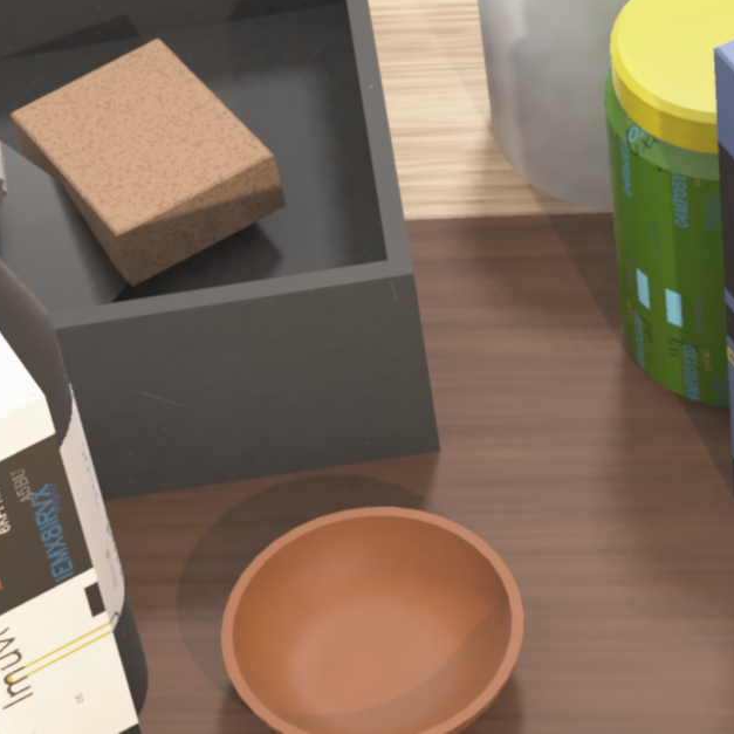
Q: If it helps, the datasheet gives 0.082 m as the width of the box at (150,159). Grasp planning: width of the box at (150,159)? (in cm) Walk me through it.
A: Real span = 8.2 cm (from the question)
There's nothing to calculate: the width is 8.2 cm.
